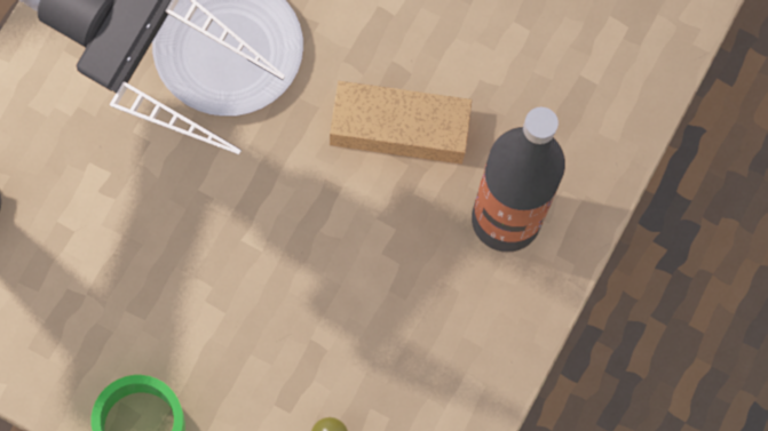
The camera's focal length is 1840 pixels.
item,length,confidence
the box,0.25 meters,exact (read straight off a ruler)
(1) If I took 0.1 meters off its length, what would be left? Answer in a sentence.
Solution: That would be 0.15 meters.
